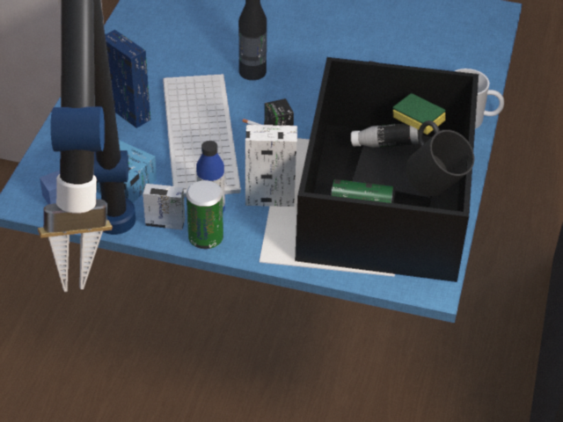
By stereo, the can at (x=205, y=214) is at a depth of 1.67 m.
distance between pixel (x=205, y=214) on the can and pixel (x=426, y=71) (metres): 0.41
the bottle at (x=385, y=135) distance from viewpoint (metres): 1.81
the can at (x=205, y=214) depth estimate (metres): 1.67
